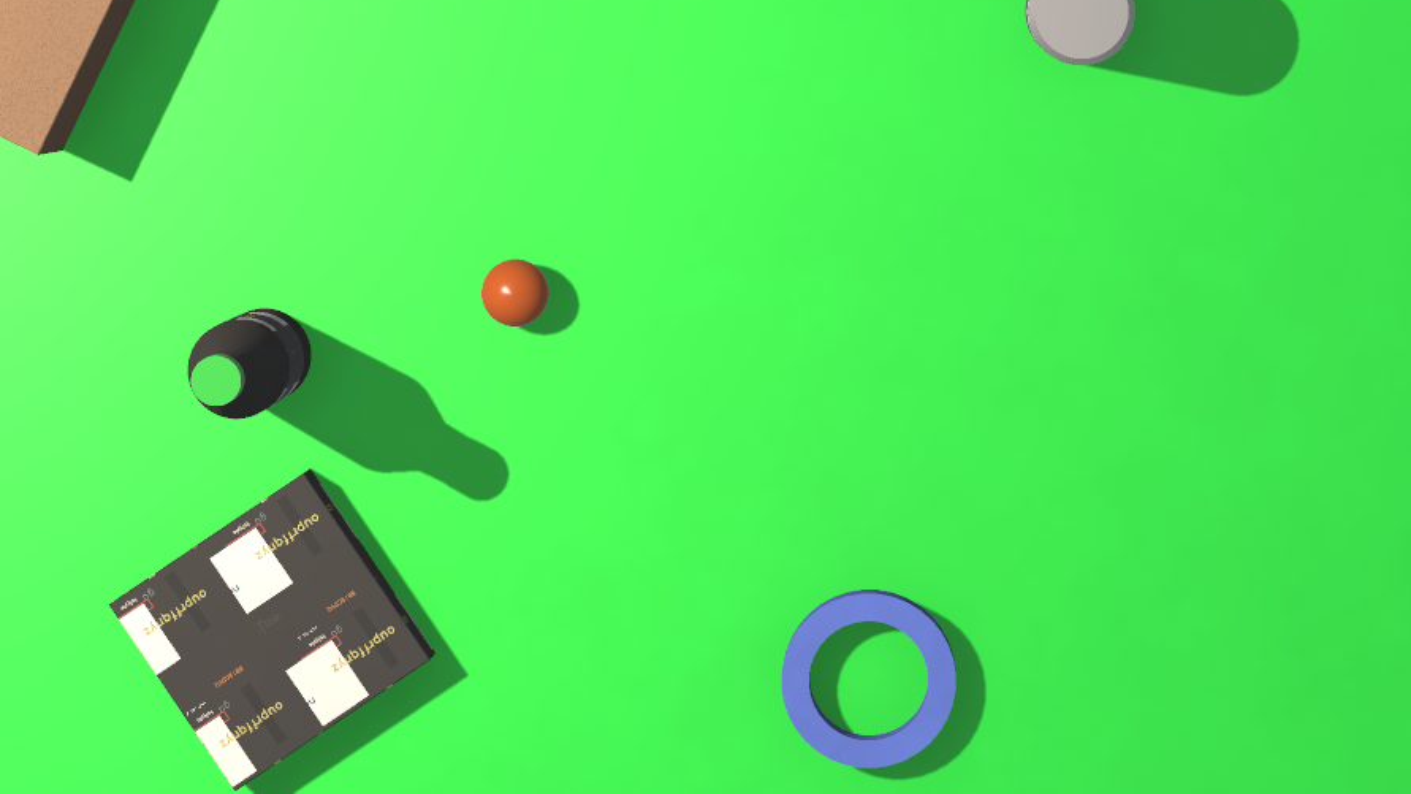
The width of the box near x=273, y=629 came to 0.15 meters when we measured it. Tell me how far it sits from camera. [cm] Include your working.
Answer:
Actual span: about 15.0 cm, as given
Edges: (173, 697), (372, 562)
Span in the image = sqrt((372 - 173)^2 + (697 - 562)^2) = 240 px
Focal length: about 5460 px
Depth = focal length * actual span / span in the image = 5460 * 15.0 / 240 = 341.2 cm
